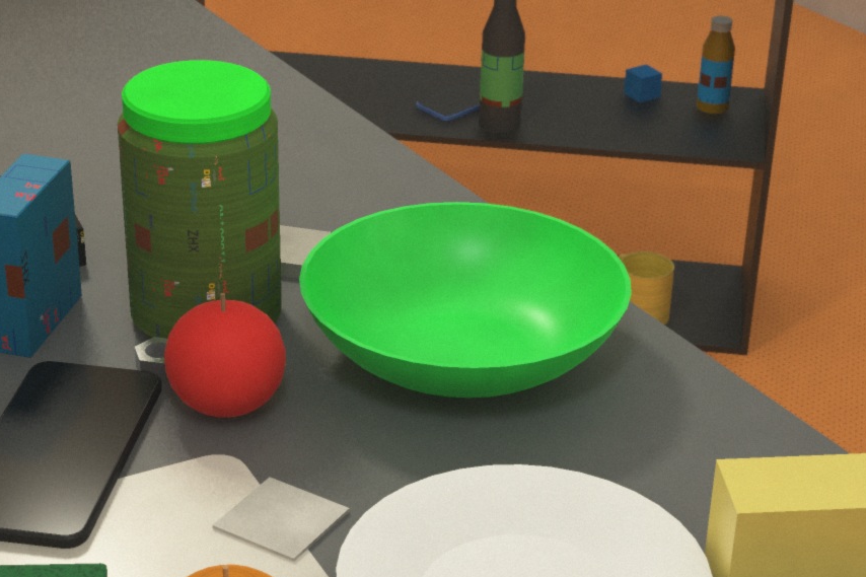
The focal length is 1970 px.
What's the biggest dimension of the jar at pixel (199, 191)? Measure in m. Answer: 0.135
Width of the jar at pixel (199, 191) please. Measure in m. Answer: 0.087
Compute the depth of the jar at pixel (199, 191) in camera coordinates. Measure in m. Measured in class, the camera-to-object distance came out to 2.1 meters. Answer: 2.1
